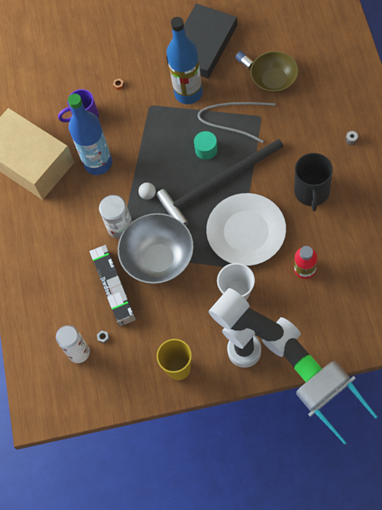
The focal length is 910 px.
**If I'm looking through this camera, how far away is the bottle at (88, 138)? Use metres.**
2.18 m.

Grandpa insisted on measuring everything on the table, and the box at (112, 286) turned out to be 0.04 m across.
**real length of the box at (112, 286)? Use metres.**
0.2 m.

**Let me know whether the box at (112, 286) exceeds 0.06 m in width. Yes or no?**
No.

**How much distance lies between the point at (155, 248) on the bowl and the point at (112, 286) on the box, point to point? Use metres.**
0.15 m.

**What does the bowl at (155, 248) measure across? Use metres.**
0.18 m.

